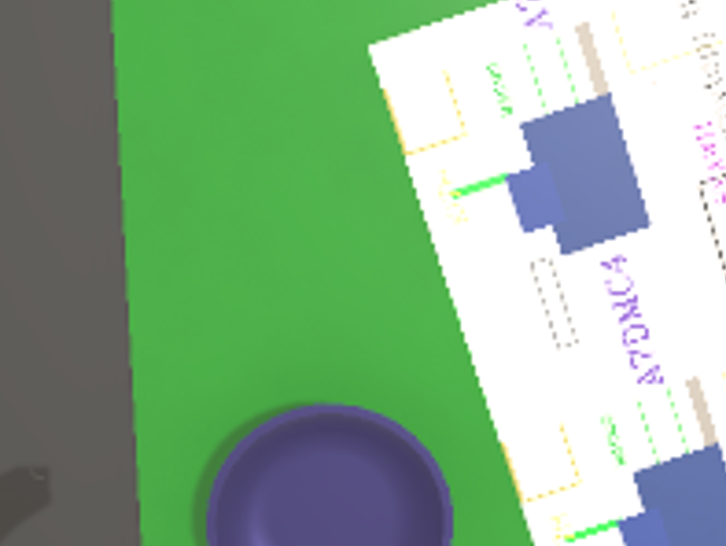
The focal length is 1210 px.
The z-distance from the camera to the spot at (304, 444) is 385 millimeters.
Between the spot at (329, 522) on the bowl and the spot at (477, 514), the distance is 48 millimeters.
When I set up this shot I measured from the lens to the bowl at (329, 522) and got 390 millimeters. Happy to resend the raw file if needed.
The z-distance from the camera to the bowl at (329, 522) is 390 millimeters.
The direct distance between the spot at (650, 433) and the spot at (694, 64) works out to 118 millimeters.
